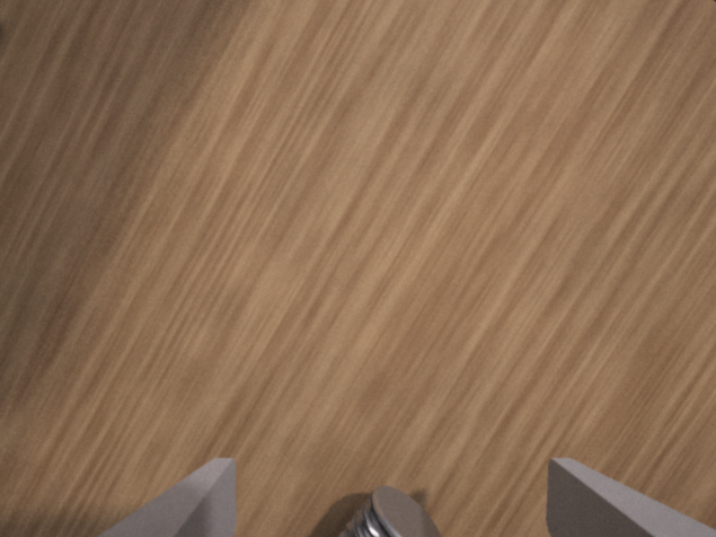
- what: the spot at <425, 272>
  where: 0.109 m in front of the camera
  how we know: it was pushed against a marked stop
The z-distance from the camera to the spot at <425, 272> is 0.109 m.
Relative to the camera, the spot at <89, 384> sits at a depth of 0.113 m.
